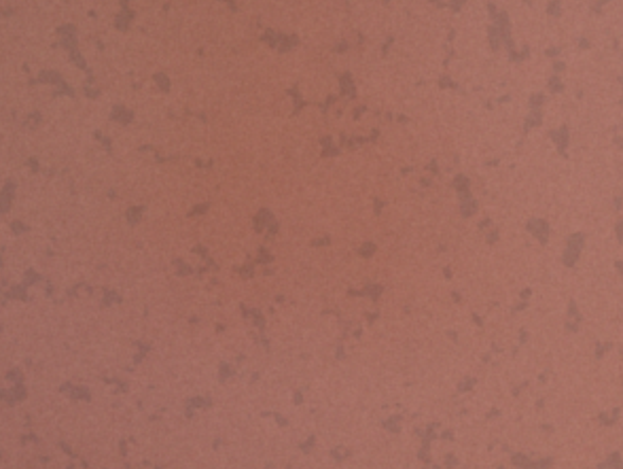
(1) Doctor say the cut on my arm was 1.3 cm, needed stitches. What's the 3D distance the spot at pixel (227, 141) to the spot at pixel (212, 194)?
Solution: Approximately 1.4 cm
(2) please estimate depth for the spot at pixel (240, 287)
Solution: Approximately 24 cm
